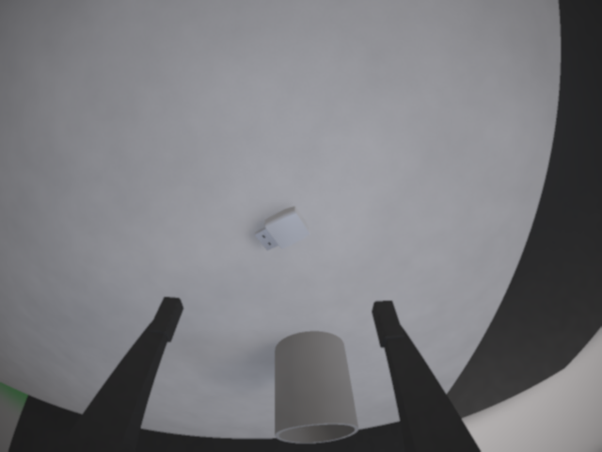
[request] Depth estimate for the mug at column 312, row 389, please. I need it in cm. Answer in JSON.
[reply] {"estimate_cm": 18}
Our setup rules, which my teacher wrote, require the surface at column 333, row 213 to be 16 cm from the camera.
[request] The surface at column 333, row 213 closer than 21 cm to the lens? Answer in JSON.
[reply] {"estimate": true}
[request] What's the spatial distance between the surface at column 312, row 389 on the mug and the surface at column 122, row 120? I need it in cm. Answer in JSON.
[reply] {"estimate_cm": 22}
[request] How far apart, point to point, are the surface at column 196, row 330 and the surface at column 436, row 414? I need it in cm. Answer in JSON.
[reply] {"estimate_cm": 21}
